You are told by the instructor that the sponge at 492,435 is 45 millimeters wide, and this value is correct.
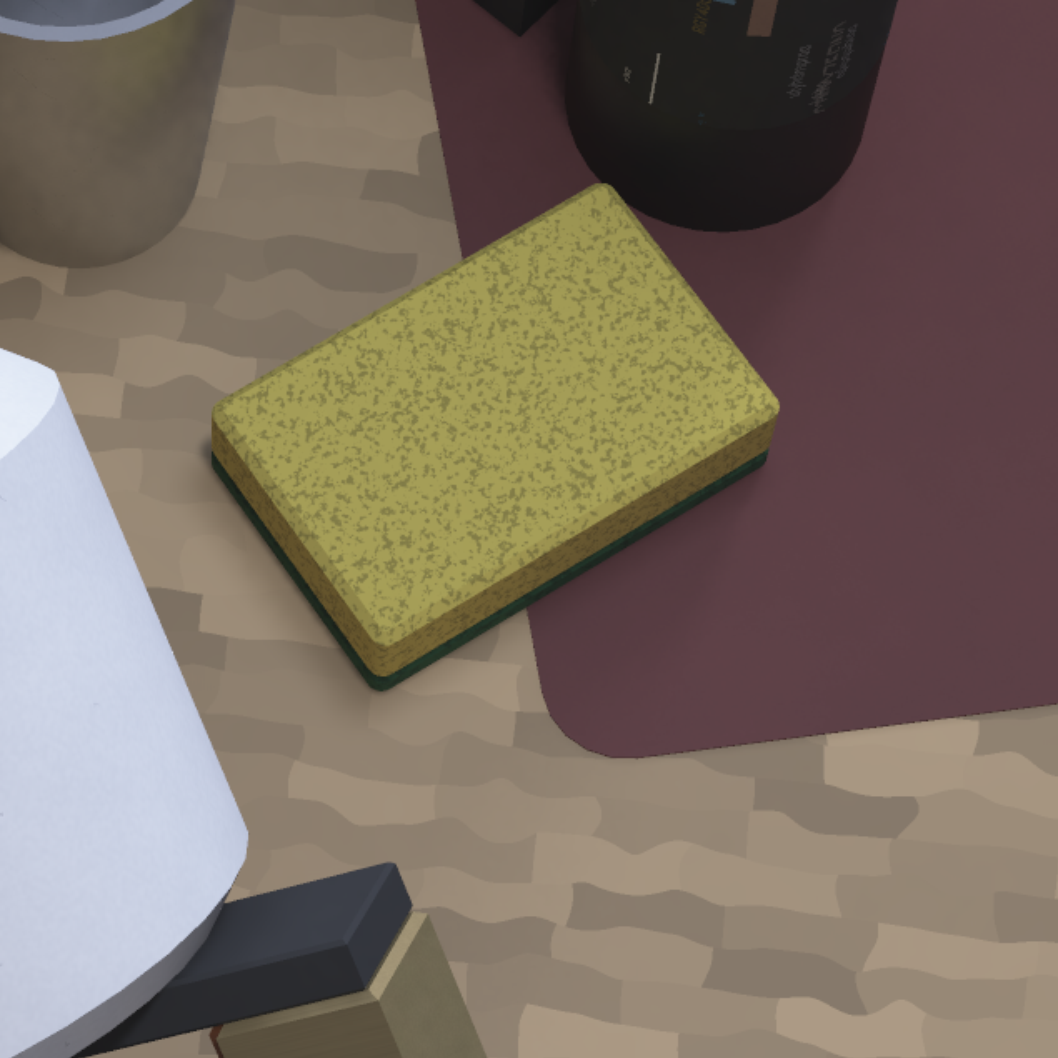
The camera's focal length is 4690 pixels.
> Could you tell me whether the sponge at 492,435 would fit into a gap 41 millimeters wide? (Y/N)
N
